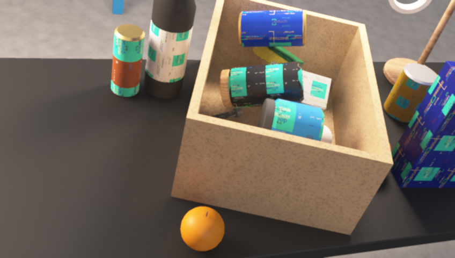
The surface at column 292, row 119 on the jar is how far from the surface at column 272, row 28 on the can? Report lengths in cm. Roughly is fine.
approximately 20 centimetres
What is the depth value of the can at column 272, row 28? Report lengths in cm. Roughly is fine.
approximately 91 centimetres
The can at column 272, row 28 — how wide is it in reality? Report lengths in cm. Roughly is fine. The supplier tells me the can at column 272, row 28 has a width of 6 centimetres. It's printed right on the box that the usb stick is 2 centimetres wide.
6 centimetres
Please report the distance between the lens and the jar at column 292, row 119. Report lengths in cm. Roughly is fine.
approximately 75 centimetres
